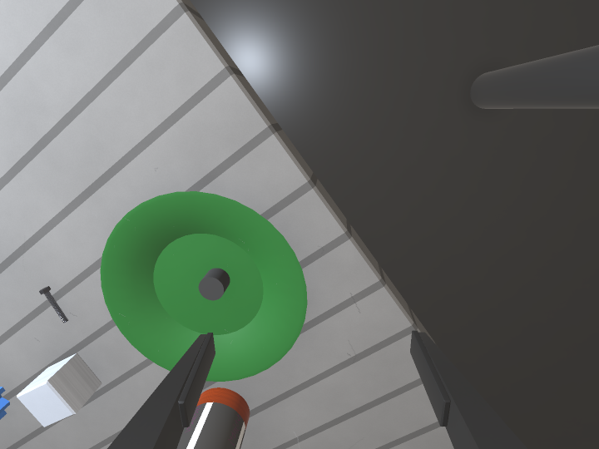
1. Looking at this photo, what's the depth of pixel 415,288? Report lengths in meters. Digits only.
1.118
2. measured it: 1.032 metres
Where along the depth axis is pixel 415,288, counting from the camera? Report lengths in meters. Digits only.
1.032
